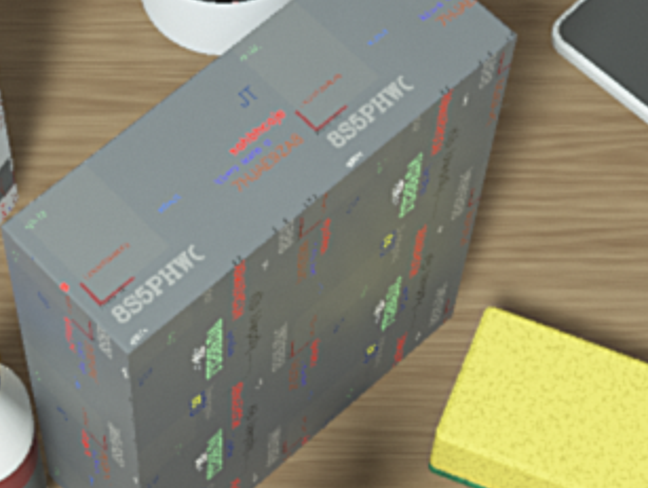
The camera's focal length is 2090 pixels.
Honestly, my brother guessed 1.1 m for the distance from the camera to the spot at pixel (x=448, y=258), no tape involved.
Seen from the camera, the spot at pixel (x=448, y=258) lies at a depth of 0.821 m.
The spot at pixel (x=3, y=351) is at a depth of 0.869 m.
